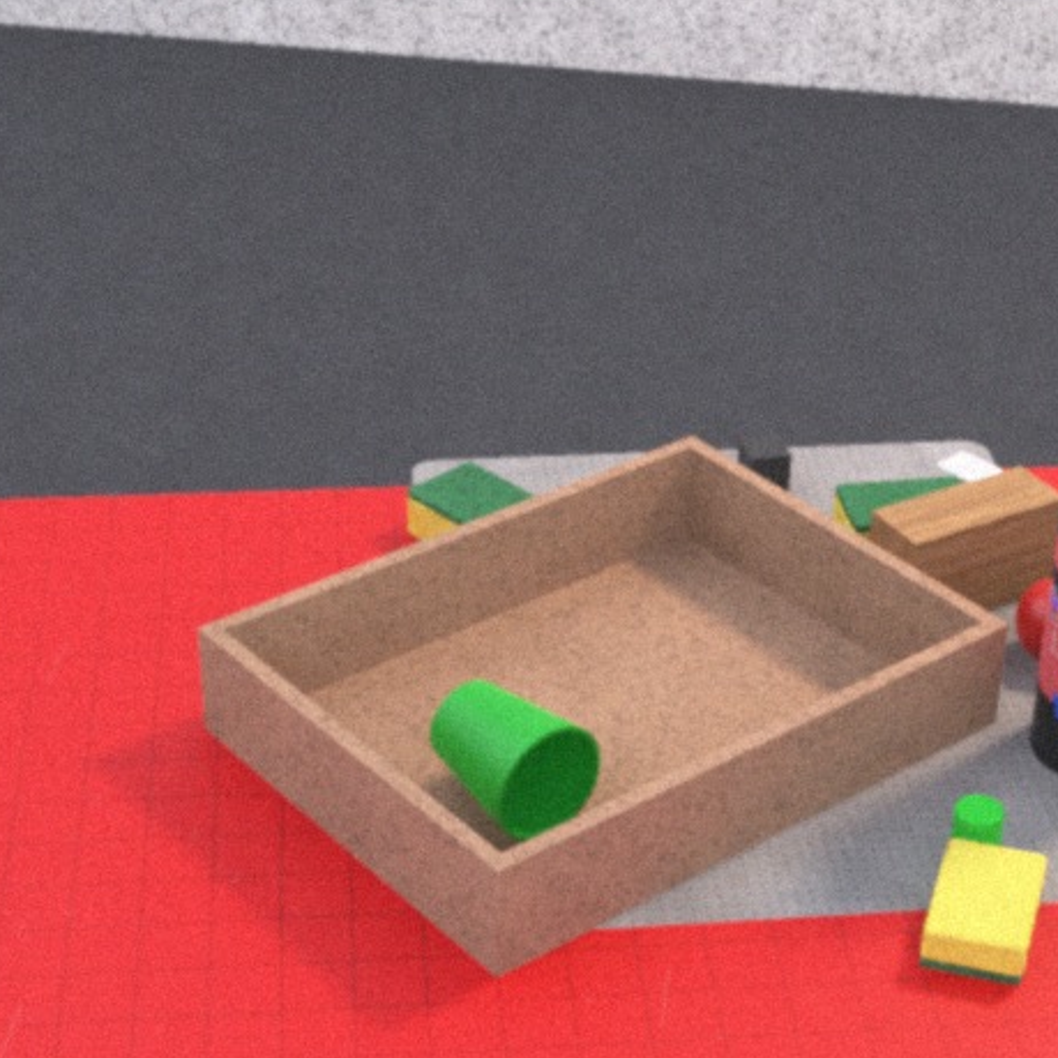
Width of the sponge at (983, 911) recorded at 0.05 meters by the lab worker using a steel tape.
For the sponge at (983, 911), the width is 0.05 meters.
